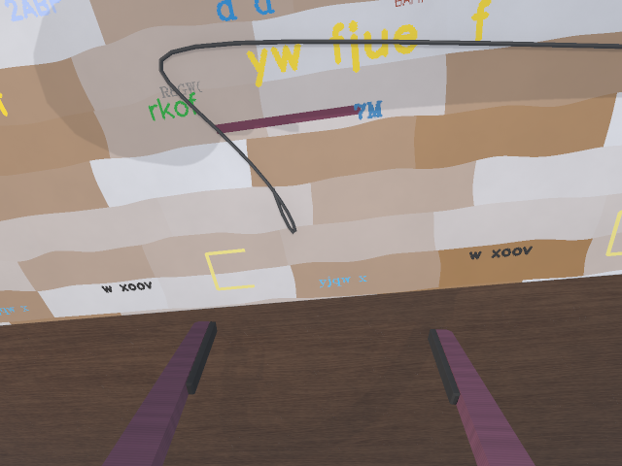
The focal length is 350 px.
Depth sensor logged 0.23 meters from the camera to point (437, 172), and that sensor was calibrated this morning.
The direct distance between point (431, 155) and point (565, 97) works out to 0.08 meters.
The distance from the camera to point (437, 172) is 0.23 meters.
